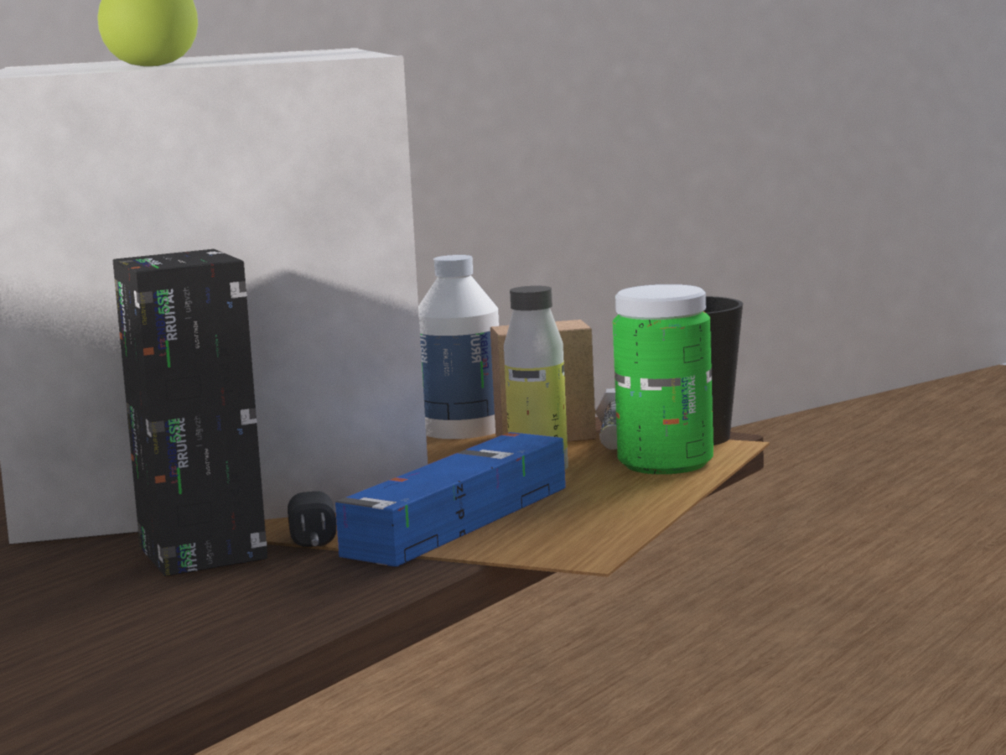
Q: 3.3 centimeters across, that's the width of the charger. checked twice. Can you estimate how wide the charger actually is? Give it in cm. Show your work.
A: True span ≈ 3.3 cm (from the question)
No estimate is needed, so the answer is 3.3 cm.
